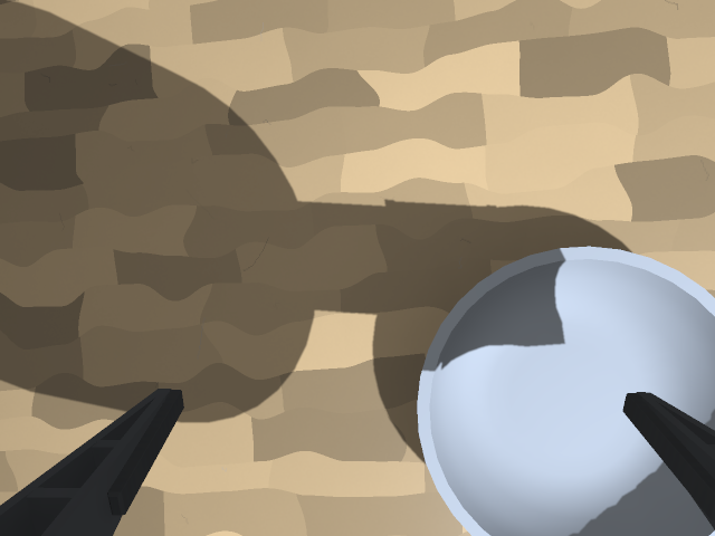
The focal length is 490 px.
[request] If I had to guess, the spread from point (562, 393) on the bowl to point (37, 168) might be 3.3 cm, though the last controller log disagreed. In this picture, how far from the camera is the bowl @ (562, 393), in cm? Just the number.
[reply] 13.1
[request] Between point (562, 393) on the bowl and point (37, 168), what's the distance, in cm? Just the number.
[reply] 17.2
